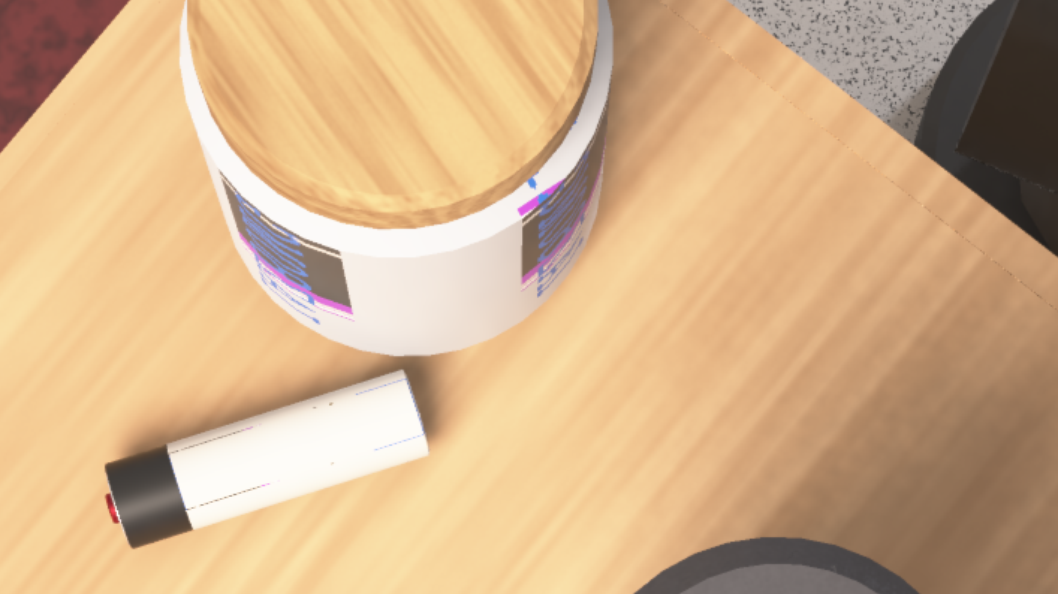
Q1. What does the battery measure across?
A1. 14 millimeters

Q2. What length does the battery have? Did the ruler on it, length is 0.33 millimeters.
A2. It looks closer to 51 millimeters, so I'd double-check that 0.33 millimeters.

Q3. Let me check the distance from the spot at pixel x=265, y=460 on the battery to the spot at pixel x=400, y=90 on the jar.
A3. 98 millimeters

